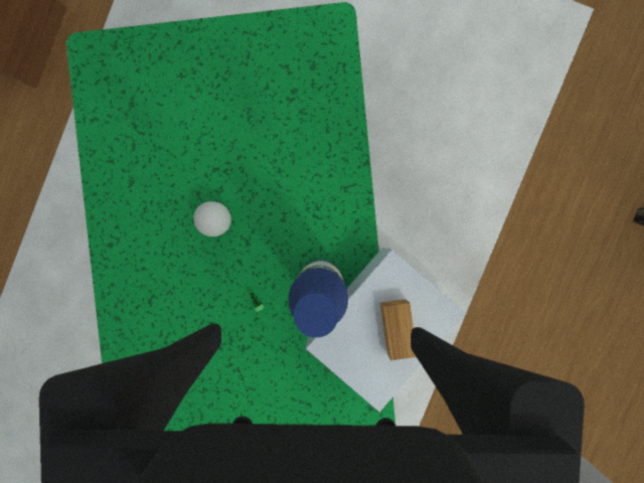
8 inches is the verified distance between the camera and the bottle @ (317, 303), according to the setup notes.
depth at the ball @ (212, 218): 13 inches
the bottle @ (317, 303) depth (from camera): 8 inches
